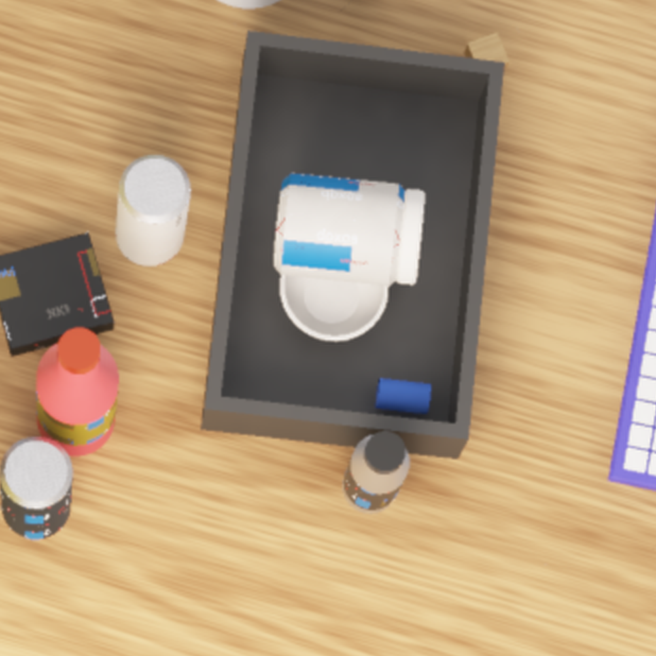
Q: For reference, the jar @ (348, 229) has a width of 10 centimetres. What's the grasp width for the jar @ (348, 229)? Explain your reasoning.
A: Real size = 10.0 cm (your figure)
So the width is 10.0 cm.
